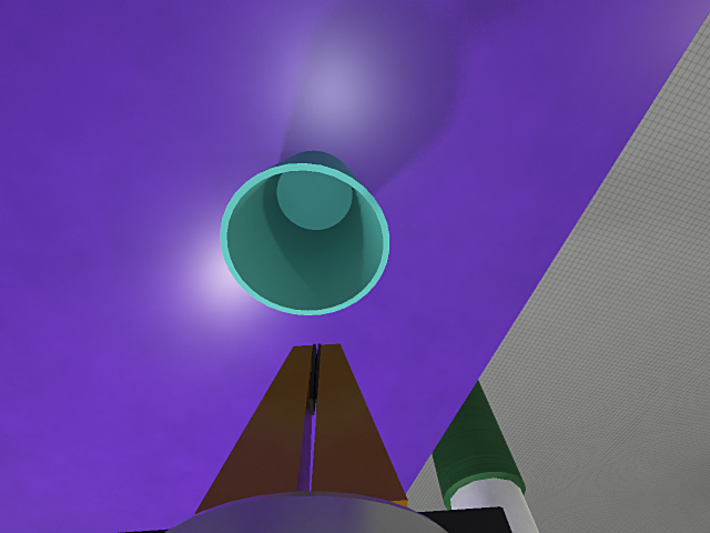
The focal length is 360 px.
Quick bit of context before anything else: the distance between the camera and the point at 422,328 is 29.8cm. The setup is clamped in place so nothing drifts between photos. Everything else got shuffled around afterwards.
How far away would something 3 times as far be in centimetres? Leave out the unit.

89.4

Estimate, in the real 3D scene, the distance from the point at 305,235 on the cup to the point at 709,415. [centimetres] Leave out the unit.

253.1

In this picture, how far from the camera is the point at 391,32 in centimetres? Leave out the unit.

19.6

